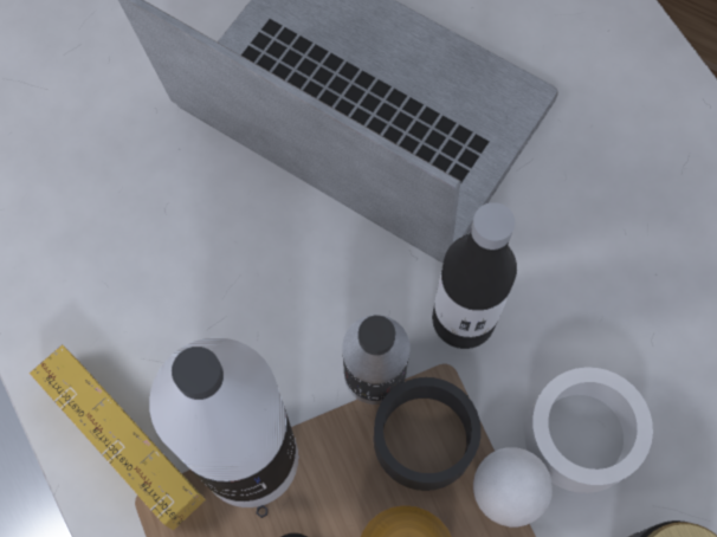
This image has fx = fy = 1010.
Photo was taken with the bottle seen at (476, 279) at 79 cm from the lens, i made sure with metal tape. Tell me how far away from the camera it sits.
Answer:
Using the given value, 79 cm.
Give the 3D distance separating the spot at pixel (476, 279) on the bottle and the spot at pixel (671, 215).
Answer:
I get 29.3 cm.
